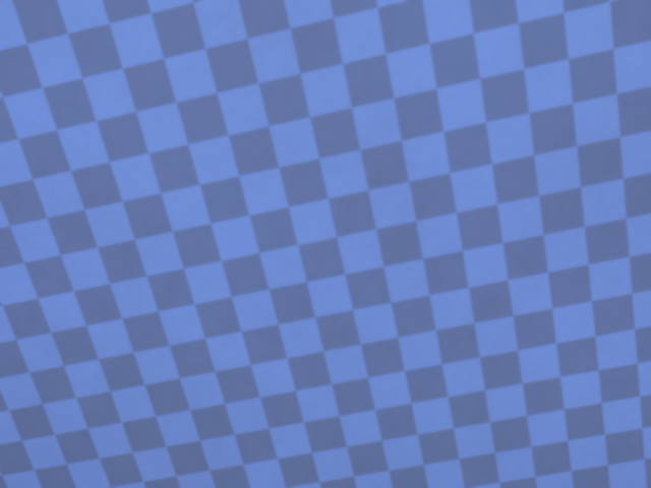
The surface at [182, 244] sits 11.7 cm from the camera.
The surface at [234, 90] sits 10.8 cm from the camera.
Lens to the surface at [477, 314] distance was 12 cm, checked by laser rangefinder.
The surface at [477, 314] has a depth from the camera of 12 cm.
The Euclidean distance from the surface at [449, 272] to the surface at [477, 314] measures 1.2 cm.
